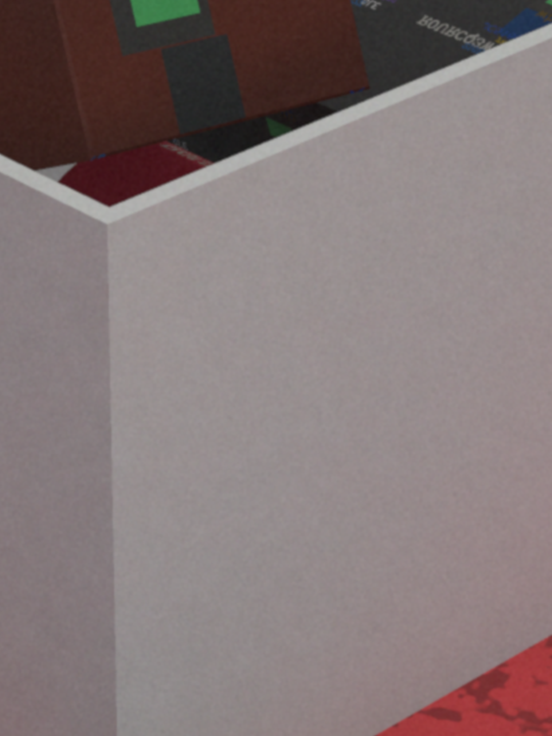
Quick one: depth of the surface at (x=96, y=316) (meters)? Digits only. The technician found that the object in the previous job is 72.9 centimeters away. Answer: 0.765
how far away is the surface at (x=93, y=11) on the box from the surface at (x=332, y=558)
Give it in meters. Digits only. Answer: 0.148
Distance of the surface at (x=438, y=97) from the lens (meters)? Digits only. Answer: 0.814
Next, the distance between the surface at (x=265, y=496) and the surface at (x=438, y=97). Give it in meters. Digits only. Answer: 0.099
